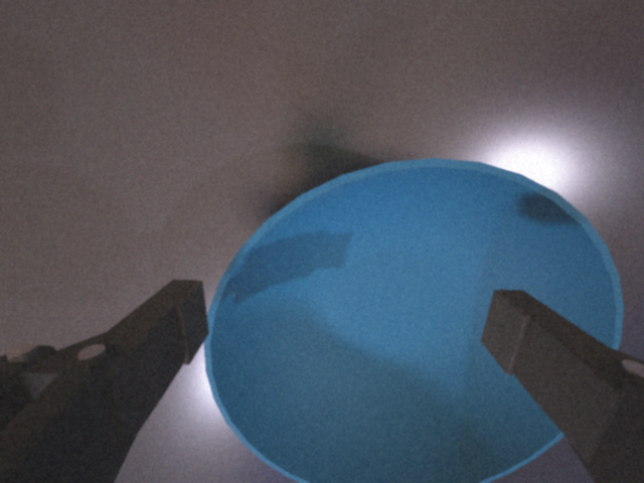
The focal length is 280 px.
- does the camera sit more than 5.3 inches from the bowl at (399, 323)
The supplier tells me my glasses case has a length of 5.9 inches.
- yes
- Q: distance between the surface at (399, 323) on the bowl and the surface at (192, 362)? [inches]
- ~5.9 inches
